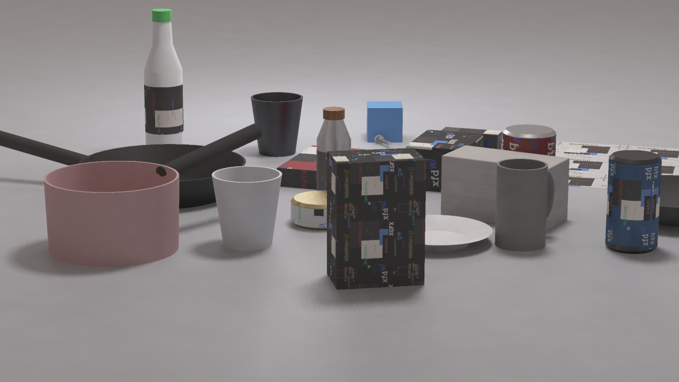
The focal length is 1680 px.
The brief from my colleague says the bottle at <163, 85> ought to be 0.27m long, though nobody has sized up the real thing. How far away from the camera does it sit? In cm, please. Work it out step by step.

True size ≈ 20.9 cm
Edges: (161, 8), (164, 143)
Size in pixels = √((164 - 161)² + (143 - 8)²) = 135 px
Distance = focal length × true size / size in pixels = 1680 × 20.9 / 135 = 260.1 cm
